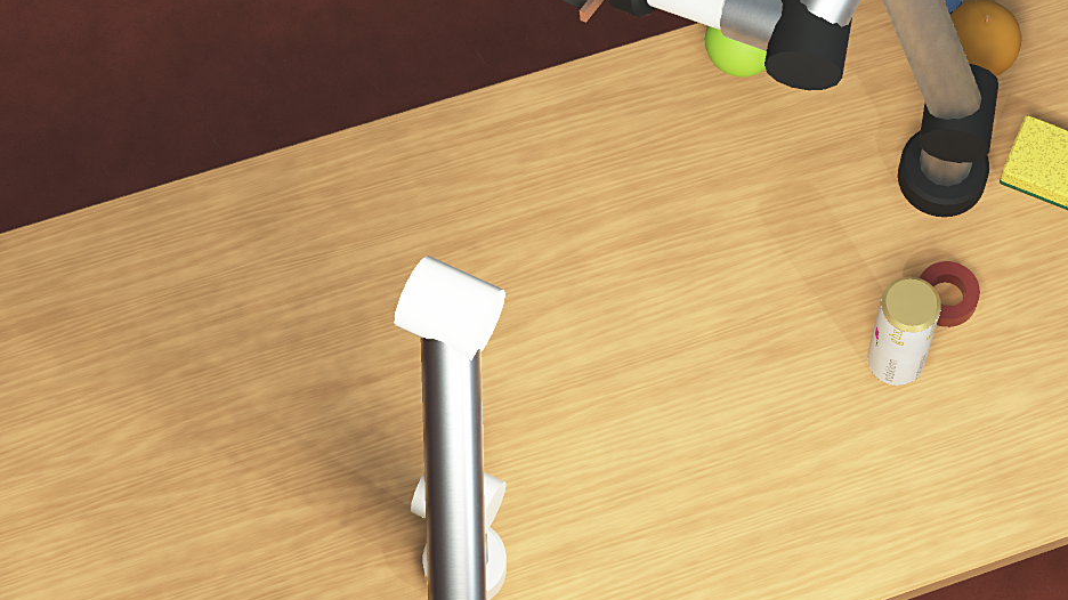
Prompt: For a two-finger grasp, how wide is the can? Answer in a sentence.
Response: In reality, the can is 0.05 m wide.

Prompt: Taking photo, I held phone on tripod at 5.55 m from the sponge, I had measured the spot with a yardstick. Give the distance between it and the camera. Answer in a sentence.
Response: Seen from the camera, the sponge lies at a depth of 5.55 m.

